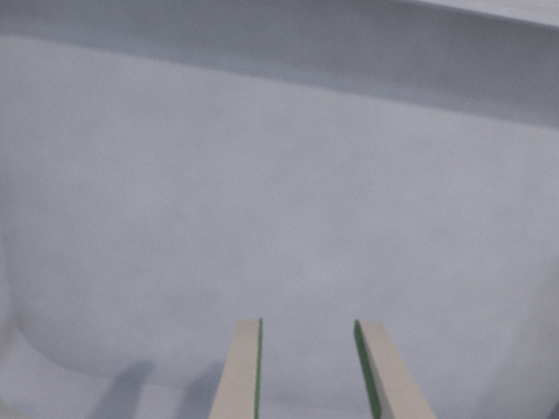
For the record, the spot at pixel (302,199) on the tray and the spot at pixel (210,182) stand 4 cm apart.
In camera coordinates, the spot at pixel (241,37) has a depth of 15 cm.
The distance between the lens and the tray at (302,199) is 18 cm.
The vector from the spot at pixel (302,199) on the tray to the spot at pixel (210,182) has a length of 4 cm.
